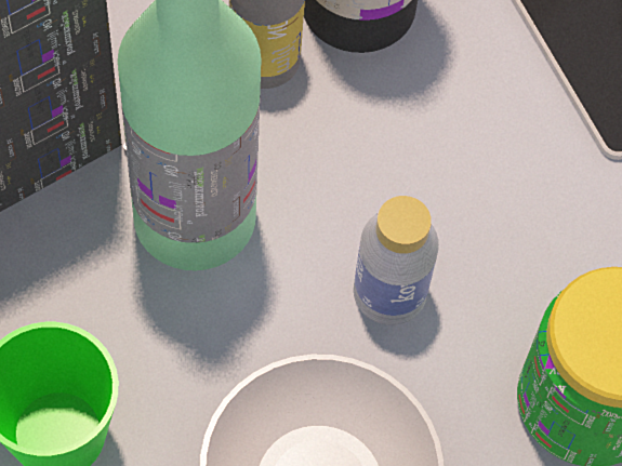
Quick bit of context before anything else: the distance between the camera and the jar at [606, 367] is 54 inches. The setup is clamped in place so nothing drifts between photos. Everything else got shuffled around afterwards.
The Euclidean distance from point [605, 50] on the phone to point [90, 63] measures 19.1 inches.
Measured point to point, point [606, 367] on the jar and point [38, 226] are 19.9 inches apart.
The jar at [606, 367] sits 54 inches from the camera.
